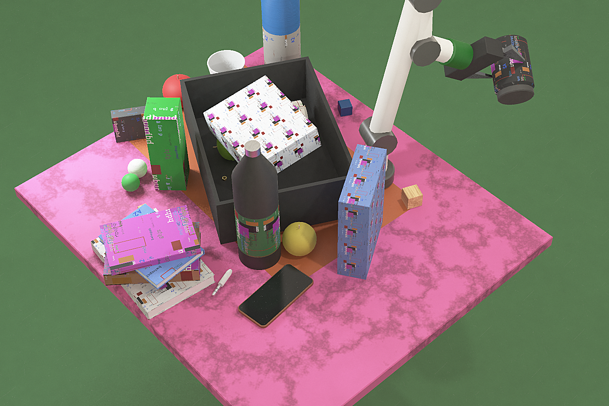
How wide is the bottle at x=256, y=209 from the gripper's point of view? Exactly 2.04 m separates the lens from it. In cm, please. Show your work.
Depth = 204.0 cm (given)
Edge pixels: (234, 206), (278, 204)
Apparent size = √((278 − 234)² + (206 − 204)²) = 44 px
Focal length ≈ 1050 px
Real size = depth × apparent size / focal length = 204.0 × 44 / 1050 = 8.5 cm
